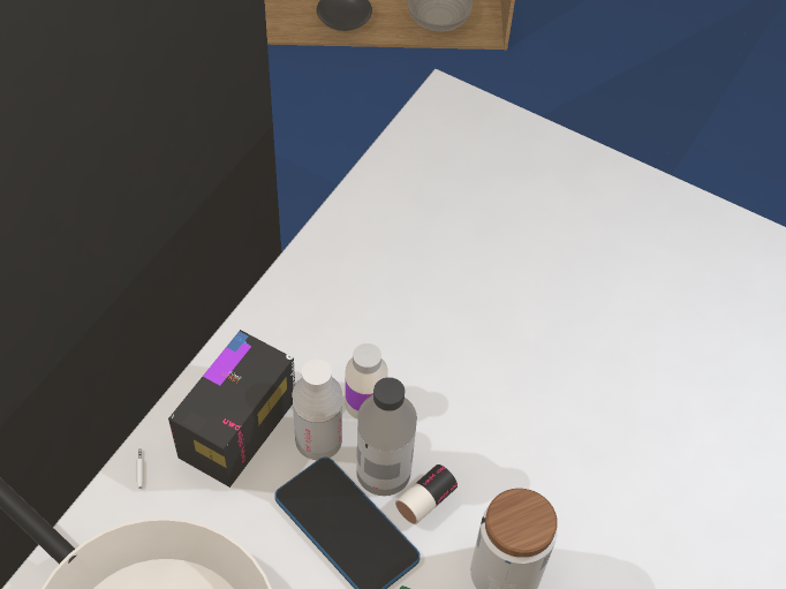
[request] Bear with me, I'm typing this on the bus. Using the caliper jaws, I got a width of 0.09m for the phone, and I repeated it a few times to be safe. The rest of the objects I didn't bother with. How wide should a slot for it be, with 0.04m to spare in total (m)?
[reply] 0.13m
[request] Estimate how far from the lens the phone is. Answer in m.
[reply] About 1.47m
